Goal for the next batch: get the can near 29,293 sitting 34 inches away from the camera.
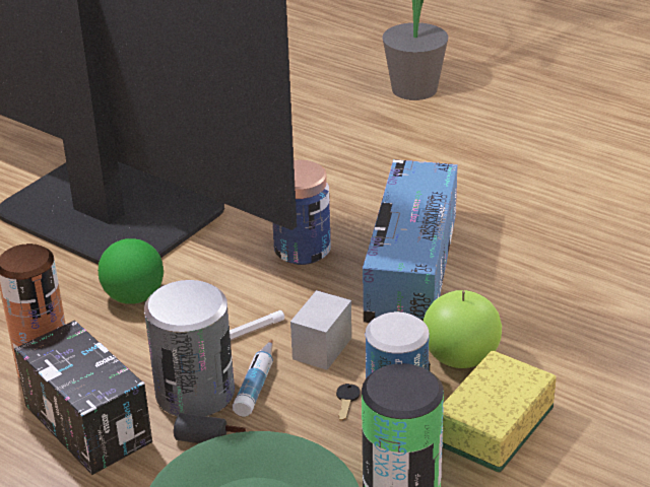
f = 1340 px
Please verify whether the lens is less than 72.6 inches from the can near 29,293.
Yes

